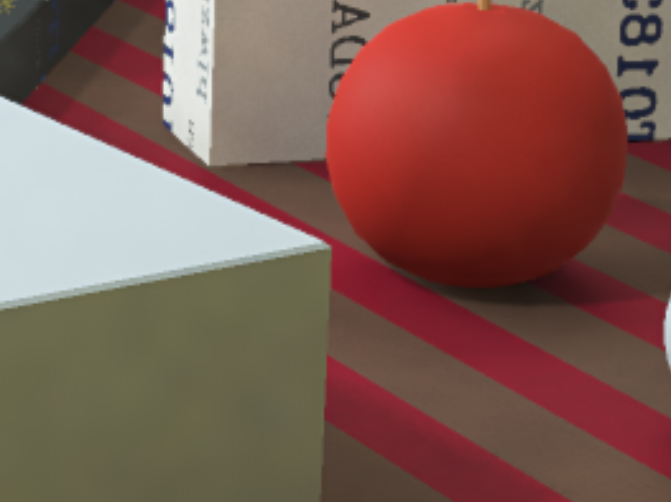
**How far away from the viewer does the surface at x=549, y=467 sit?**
About 509 millimeters.

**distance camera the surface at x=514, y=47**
Looks like 577 millimeters.

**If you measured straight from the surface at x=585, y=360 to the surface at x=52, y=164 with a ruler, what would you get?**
125 millimeters or so.

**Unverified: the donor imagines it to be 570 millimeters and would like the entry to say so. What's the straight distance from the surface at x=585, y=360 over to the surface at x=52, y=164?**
Approximately 125 millimeters.

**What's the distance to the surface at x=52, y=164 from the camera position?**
The surface at x=52, y=164 sits about 488 millimeters away.

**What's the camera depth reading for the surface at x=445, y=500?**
About 493 millimeters from the camera.

